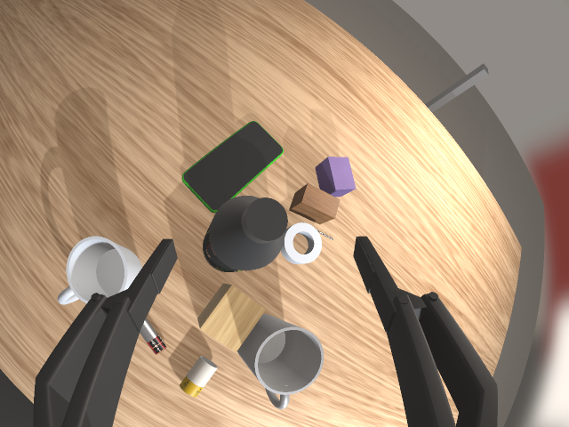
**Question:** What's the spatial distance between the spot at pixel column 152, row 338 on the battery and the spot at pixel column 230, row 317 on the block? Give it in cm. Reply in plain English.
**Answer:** It's about 10.8 centimeters.

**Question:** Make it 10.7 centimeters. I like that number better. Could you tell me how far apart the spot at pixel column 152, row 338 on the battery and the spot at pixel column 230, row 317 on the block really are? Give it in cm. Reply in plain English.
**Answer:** Around 10.8 centimeters, point to point.

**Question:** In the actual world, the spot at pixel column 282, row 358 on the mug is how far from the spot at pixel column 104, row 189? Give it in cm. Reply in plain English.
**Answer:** Approximately 32.4 centimeters.

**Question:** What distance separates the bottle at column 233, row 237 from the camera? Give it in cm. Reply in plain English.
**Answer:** Roughly 19.6 centimeters from the viewpoint.

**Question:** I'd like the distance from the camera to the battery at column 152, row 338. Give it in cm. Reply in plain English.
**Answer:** The battery at column 152, row 338 sits about 25.9 centimeters away.

